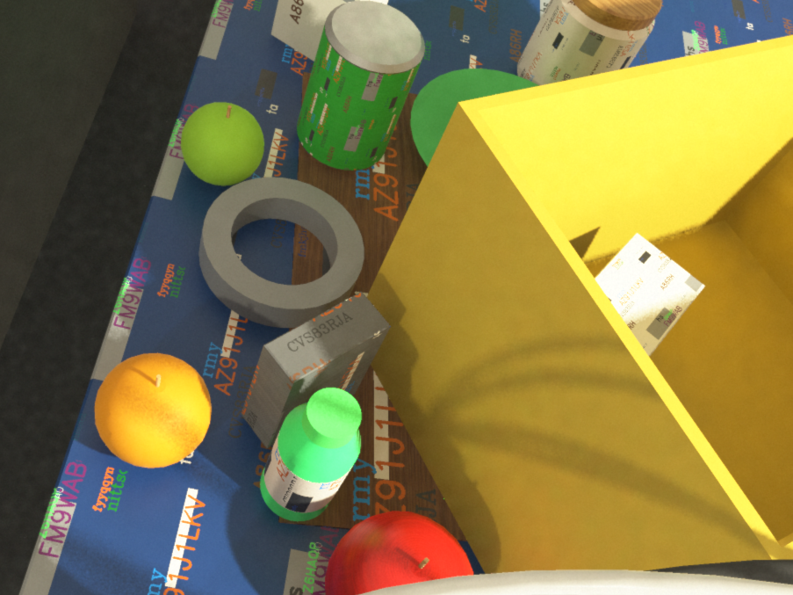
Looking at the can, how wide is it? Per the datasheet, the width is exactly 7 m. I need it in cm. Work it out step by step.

7 m can't be right, so I'll go by the picture.
Depth ≈ 66.4 cm
Opposite edges: (312, 70), (405, 101)
Apparent size = √((405 - 312)² + (101 - 70)²) = 98 px
Focal length ≈ 910 px
Physical size = depth × apparent size / focal length = 66.4 × 98 / 910 = 7.2 cm
